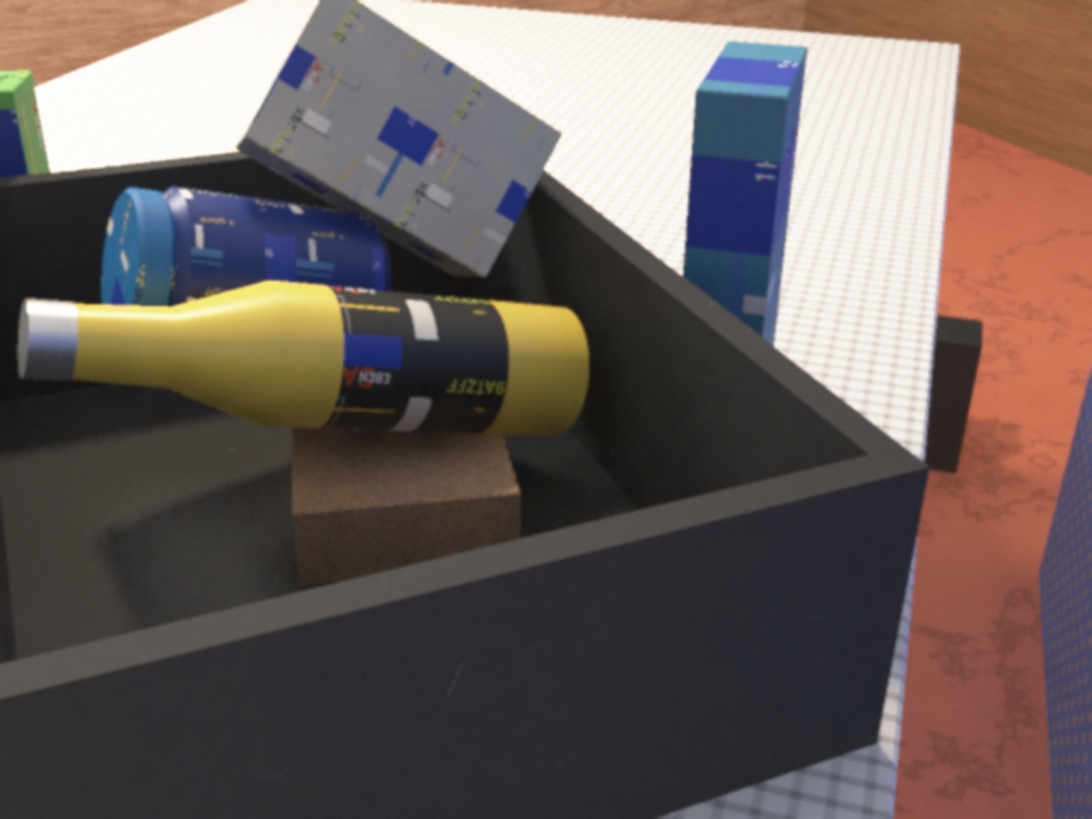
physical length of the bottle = 23 centimetres
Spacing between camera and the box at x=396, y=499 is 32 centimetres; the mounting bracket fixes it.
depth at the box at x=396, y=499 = 32 centimetres
